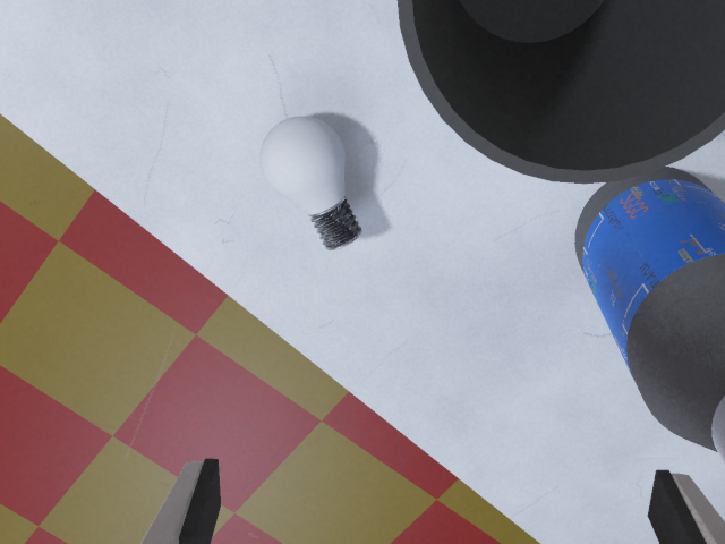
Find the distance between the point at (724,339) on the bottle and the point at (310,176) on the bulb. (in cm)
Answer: 13 cm
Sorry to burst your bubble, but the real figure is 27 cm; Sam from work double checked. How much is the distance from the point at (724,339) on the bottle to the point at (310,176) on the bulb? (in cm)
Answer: 27 cm
